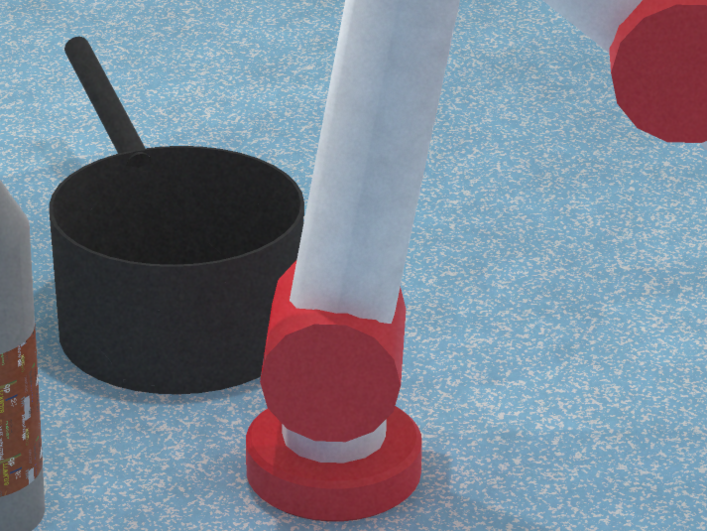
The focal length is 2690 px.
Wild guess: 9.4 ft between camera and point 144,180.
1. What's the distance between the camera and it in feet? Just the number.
7.2
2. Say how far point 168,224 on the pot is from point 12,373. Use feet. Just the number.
1.3
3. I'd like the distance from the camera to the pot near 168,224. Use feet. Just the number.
7.3
